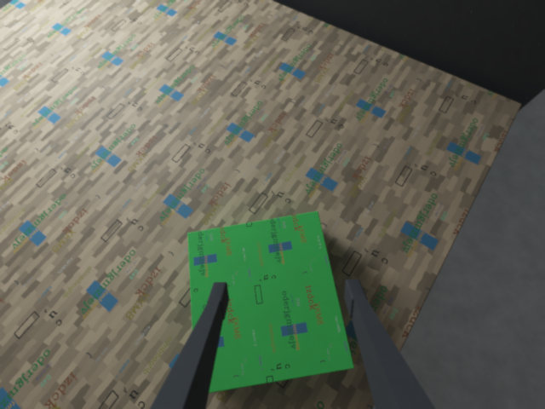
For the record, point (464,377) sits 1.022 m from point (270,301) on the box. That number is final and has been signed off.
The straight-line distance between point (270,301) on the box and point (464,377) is 1.022 m.
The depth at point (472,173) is 0.42 m.
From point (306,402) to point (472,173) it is 0.4 m.
